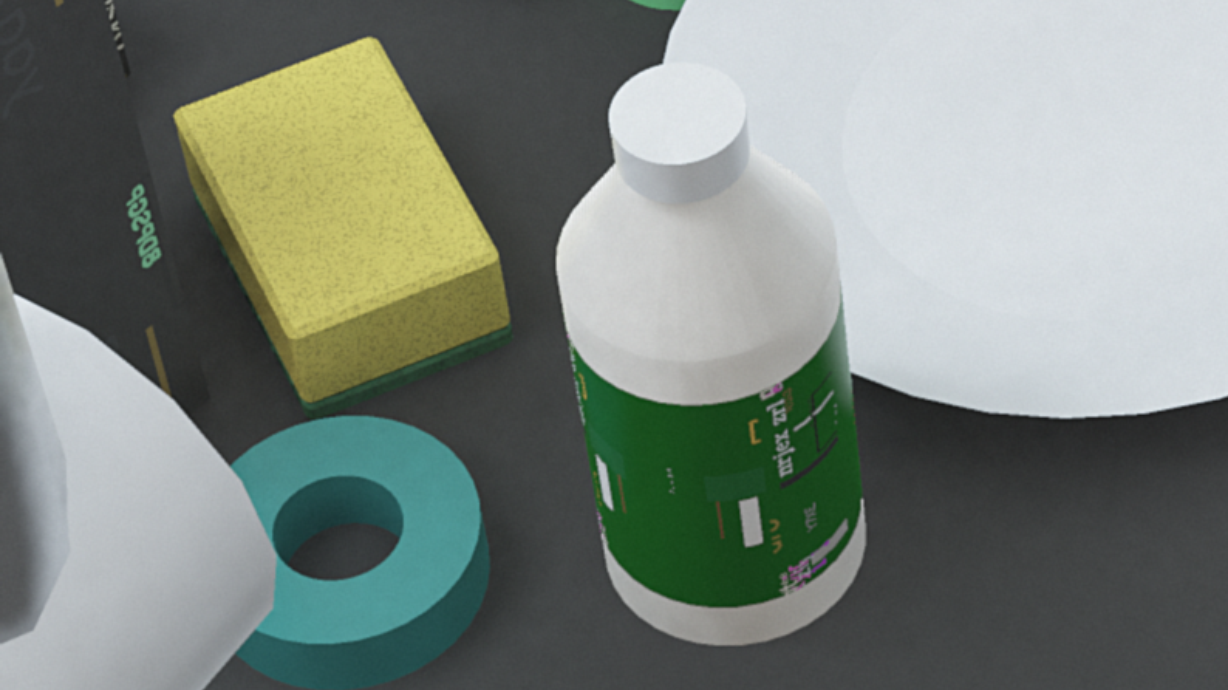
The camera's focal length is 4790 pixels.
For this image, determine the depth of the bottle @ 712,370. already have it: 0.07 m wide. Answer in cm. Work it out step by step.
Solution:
Physical size ≈ 7.0 cm (given)
Edge pixels: (573, 375), (845, 331)
Size in the image = √((845 − 573)² + (375 − 331)²) = 276 px
Depth = focal length × physical size ÷ size in the image = 4790 × 7.0 ÷ 276 = 121.5 cm
